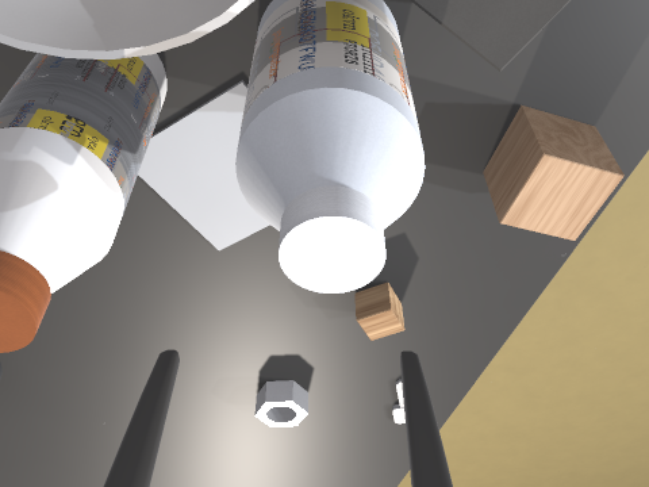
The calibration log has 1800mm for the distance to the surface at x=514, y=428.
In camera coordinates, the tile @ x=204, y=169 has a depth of 269mm.
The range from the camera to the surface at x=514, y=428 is 1800mm.
